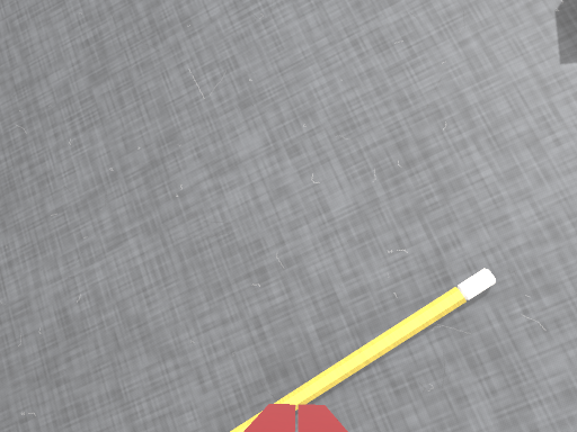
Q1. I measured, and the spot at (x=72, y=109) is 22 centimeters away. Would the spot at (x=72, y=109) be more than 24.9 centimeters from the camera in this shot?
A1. no

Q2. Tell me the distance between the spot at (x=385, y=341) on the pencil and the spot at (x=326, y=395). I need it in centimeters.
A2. 2.7

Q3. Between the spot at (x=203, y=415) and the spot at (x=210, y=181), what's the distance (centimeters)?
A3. 8.3

